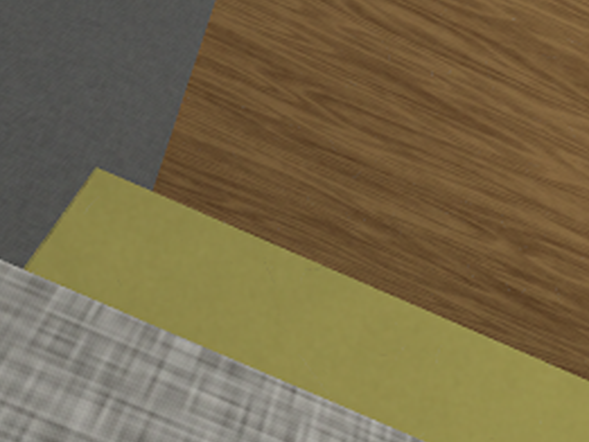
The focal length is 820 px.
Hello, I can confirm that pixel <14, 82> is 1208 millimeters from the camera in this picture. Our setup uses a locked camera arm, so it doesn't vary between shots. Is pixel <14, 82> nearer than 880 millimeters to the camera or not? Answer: No.
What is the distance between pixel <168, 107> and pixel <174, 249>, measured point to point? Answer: 1031 millimeters.
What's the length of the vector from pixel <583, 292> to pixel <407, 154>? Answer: 171 millimeters.
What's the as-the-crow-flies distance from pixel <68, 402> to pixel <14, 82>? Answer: 1063 millimeters.
